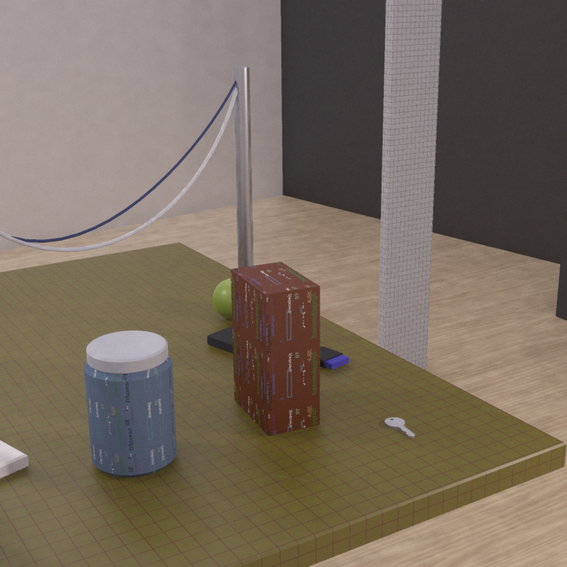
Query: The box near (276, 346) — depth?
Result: 938 mm
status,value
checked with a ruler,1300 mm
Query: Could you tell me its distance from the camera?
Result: 1300 mm
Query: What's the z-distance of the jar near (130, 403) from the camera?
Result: 1188 mm
